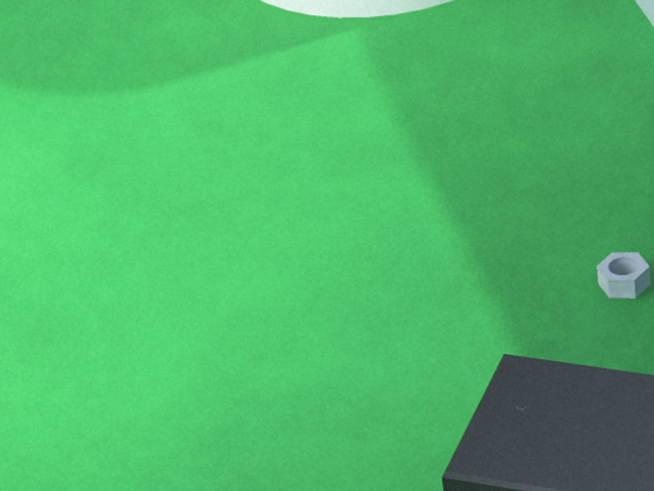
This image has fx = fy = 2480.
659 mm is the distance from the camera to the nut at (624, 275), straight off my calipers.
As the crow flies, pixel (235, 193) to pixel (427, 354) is 100 mm.
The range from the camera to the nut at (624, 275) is 659 mm.
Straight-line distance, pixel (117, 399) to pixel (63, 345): 31 mm.
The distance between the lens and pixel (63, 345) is 677 mm.
